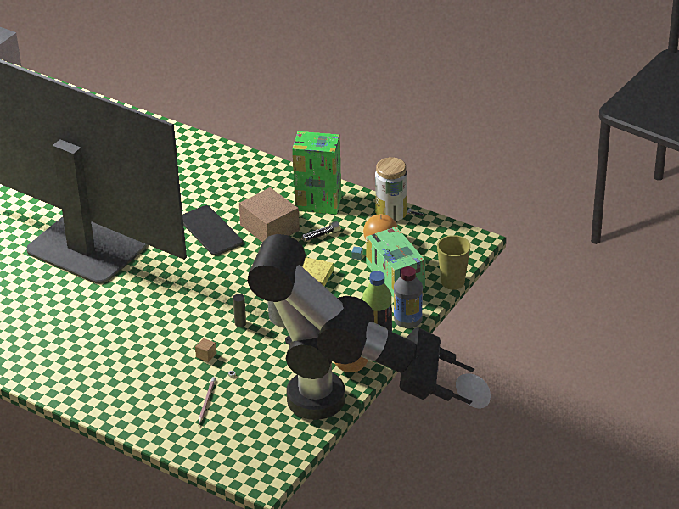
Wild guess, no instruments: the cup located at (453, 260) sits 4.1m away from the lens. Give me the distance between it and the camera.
That's 3.71m.
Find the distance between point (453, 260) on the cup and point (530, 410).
Around 1.19m.
